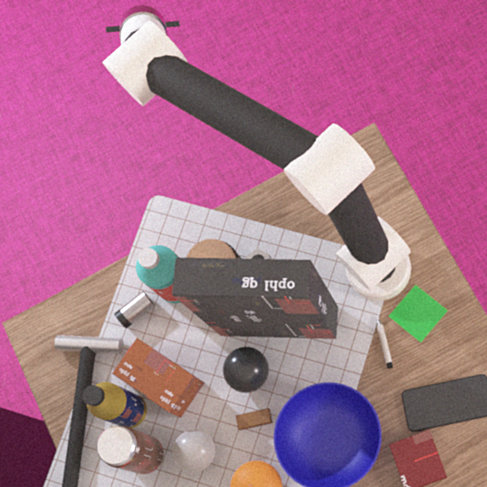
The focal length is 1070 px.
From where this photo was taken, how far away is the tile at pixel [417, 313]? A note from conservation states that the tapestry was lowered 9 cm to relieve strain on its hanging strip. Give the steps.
Physical size ≈ 6.7 cm
Opposite edges: (402, 300), (434, 326)
Size in pixels = √((434 - 402)² + (326 - 300)²) = 41 px
Distance from the camera = focal length · physical size / size in pixels = 1070 · 6.7 / 41 = 174.9 cm
